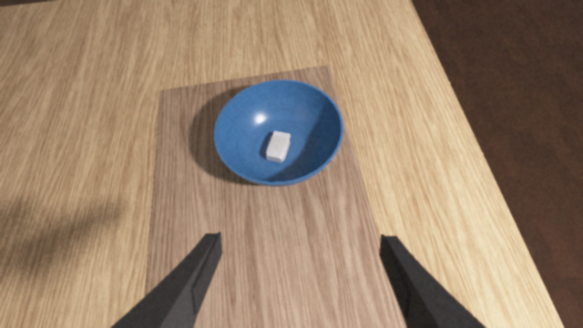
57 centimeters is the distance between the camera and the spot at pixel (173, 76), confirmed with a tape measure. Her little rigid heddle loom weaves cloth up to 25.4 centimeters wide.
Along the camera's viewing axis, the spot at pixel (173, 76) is 57 centimeters out.
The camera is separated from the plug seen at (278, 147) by 45.6 centimeters.
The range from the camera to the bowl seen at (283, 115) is 49.1 centimeters.
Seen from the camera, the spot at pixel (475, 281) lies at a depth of 37.4 centimeters.
